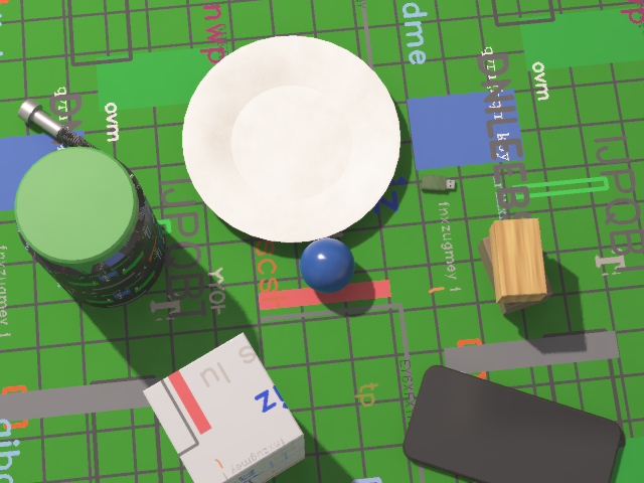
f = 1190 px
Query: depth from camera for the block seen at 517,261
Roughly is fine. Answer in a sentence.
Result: I'd say 88 centimeters.
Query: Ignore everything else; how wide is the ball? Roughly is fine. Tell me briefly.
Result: Around 4 centimeters, I'd say.
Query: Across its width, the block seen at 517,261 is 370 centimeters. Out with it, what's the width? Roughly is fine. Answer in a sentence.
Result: About 4 centimeters, going by the photo. Is 370 centimeters a typo?
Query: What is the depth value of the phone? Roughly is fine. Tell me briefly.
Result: 90 centimeters or so.
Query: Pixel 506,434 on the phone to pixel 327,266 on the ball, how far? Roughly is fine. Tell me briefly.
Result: Roughly 19 centimeters in a straight line.
